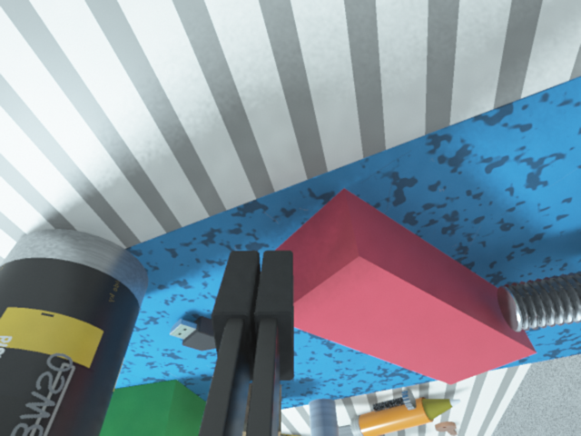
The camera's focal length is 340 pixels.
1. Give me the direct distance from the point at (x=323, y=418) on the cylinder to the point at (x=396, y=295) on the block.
roughly 20.1 centimetres
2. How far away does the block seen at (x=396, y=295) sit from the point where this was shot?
roughly 12.1 centimetres
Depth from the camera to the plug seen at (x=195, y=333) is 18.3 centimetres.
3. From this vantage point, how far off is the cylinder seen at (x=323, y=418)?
roughly 27.2 centimetres
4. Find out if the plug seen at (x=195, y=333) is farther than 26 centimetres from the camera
no
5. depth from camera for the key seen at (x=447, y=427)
roughly 33.9 centimetres
